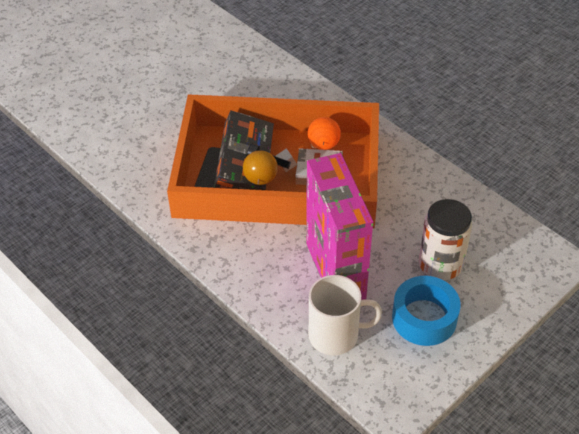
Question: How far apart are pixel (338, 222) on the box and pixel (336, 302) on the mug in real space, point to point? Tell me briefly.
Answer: Approximately 0.19 m.

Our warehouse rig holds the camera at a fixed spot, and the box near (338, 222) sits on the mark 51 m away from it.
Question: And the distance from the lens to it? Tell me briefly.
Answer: I think there's been a mix-up: it looks like 1.48 m, not 51 m.

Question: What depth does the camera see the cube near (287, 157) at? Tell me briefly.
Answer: Roughly 1.8 m from the viewpoint.

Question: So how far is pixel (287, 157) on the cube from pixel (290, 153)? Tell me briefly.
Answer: 0.08 m

